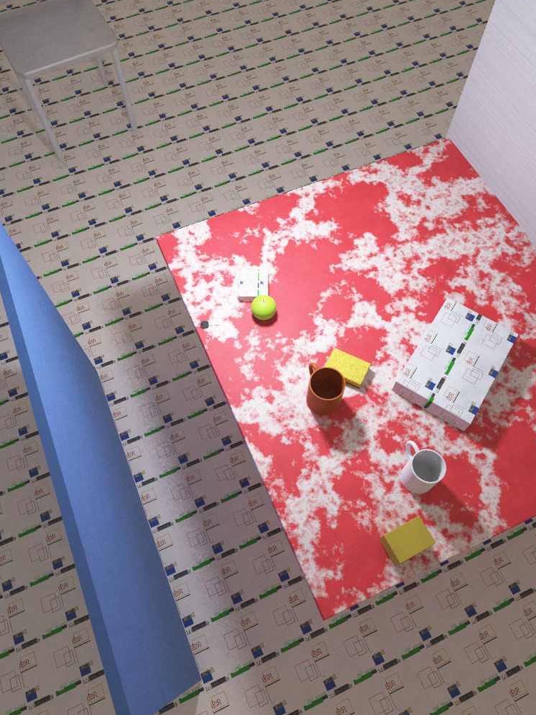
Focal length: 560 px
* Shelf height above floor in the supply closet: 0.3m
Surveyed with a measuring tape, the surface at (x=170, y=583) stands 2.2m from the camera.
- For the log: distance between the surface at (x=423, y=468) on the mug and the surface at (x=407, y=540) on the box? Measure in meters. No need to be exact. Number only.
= 0.2
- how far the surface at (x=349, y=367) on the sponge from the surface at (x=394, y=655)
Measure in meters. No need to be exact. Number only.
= 1.2
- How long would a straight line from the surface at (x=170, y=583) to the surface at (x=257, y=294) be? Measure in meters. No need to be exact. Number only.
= 1.2
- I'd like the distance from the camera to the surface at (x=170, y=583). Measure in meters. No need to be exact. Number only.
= 2.2
